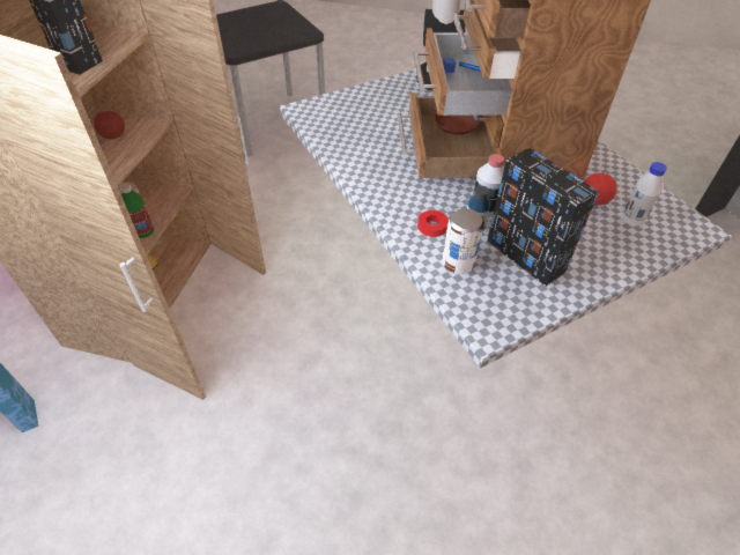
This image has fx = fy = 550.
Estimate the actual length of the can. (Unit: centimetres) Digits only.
13

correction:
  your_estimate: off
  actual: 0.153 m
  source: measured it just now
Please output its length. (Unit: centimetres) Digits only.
15.3

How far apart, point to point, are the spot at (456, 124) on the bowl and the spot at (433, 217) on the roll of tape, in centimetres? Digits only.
41.3

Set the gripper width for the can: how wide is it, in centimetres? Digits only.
7.4

